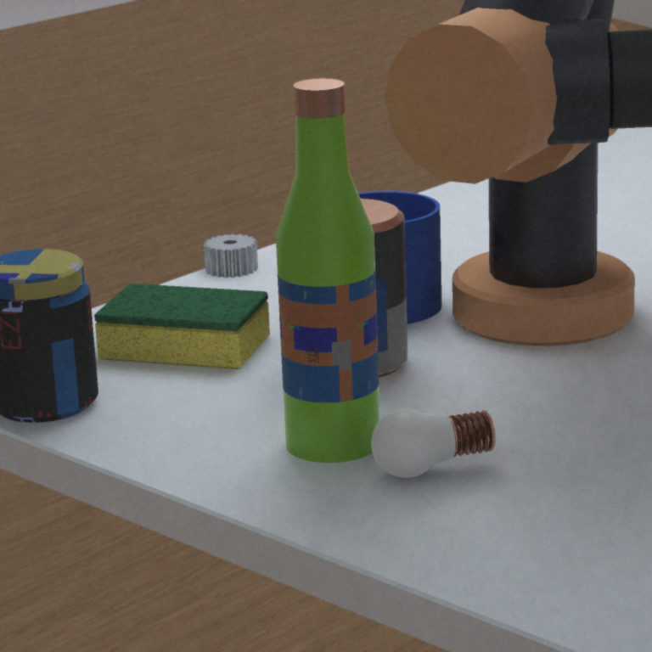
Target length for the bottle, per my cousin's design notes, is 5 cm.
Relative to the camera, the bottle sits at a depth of 116 cm.
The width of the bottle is 6 cm.
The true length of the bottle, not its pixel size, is 24 cm.
